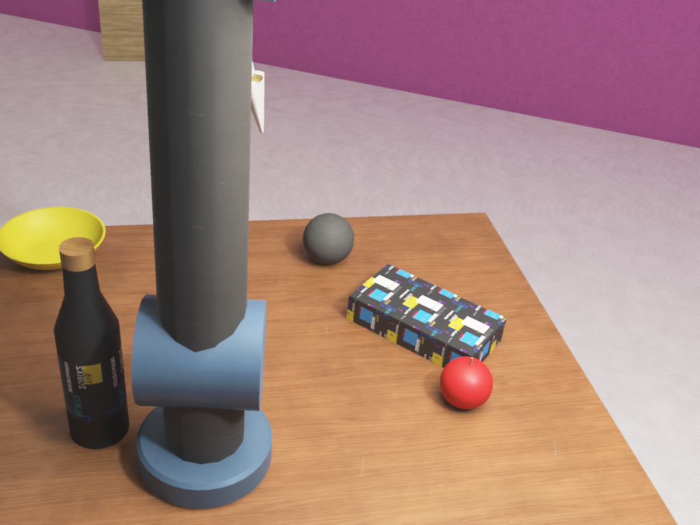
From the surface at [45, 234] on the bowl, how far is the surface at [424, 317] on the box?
The straight-line distance between the surface at [45, 234] on the bowl and the surface at [424, 317] on the box is 537 mm.

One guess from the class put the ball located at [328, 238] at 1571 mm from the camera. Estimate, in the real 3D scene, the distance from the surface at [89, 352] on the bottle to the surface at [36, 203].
The surface at [89, 352] on the bottle and the surface at [36, 203] are 1889 mm apart.

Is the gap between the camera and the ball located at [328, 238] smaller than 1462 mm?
Yes

